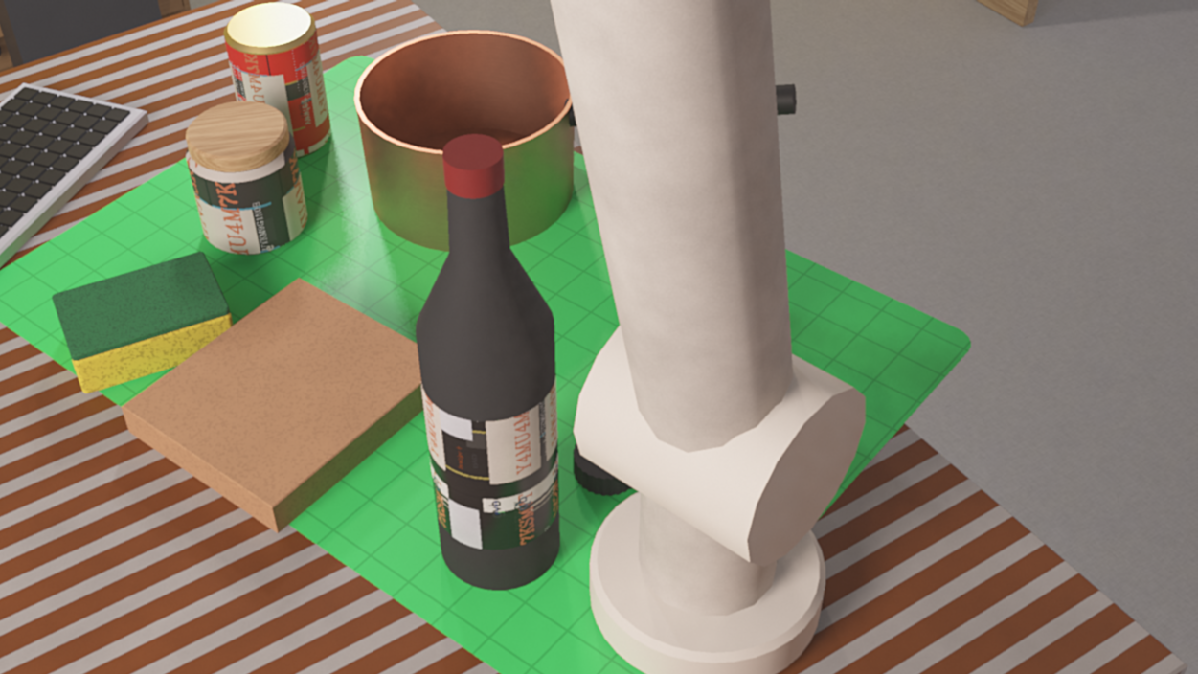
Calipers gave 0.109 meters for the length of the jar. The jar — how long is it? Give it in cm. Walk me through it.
Physical size = 10.9 cm (given)
Answer: 10.9 cm
